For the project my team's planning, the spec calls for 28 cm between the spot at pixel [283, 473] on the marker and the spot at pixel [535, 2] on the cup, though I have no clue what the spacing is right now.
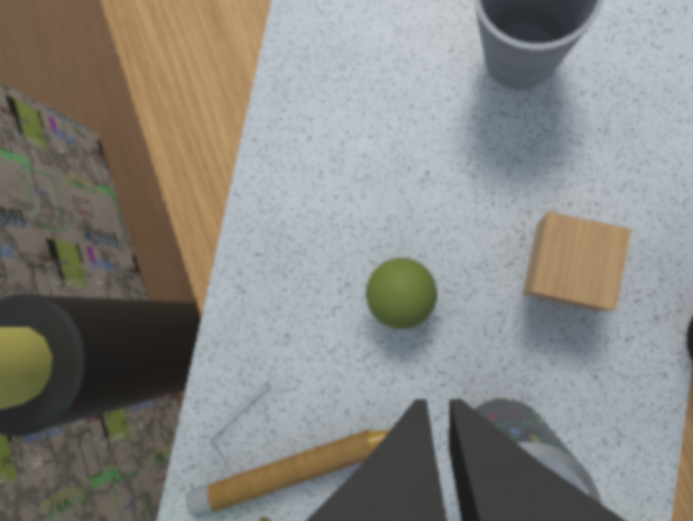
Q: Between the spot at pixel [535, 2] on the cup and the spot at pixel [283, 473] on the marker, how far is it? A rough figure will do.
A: 32 cm.
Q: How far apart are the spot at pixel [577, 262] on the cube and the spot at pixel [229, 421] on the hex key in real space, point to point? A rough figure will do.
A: 23 cm.
